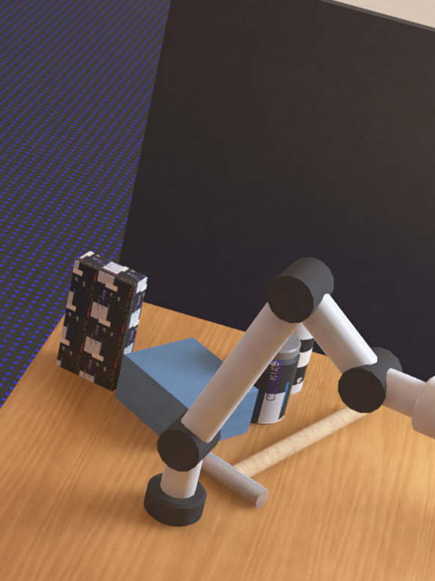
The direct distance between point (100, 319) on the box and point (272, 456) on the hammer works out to 30cm.
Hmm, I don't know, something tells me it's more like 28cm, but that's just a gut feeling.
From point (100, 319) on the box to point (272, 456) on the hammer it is 30cm.
